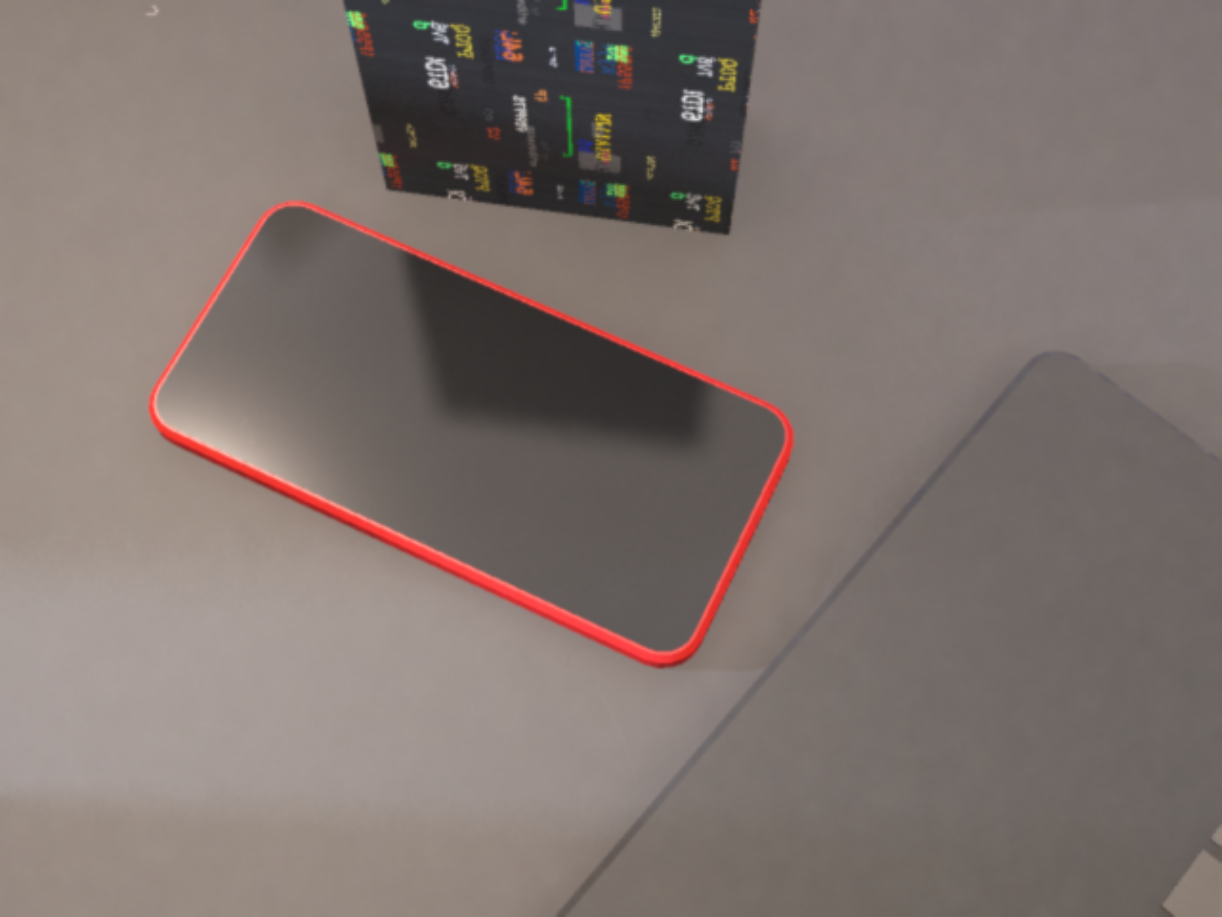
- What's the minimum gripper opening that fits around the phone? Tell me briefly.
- roughly 7.1 cm
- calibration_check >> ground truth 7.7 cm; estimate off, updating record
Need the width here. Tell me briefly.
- 7.7 cm wide.
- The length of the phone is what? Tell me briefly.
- 15.9 cm end to end.
